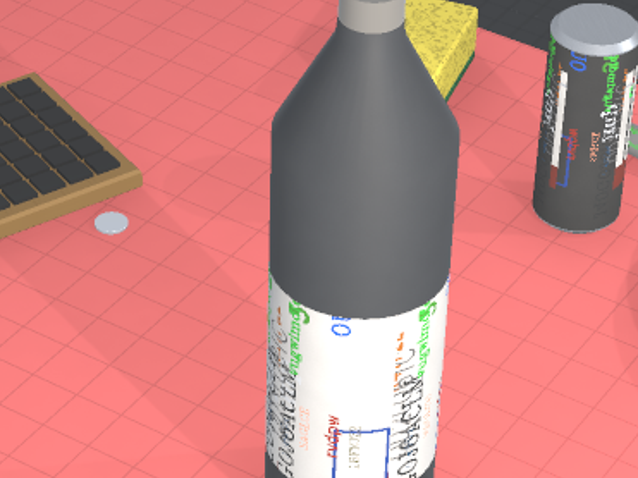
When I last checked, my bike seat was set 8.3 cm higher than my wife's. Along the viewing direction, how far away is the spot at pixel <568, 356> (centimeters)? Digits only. 137
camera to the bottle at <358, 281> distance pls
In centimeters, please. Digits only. 113.2
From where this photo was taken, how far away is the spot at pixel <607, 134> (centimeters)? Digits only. 141.6
